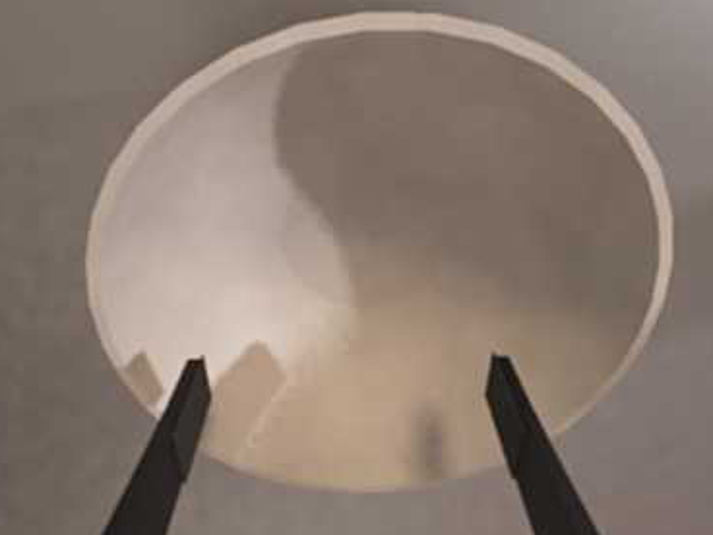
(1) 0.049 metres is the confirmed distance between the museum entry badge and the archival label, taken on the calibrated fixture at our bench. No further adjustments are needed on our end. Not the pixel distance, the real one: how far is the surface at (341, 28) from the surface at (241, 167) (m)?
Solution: Roughly 0.063 m.
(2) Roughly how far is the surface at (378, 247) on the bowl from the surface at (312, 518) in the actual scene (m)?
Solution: Roughly 0.169 m.
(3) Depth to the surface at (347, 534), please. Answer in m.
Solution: Roughly 0.274 m.
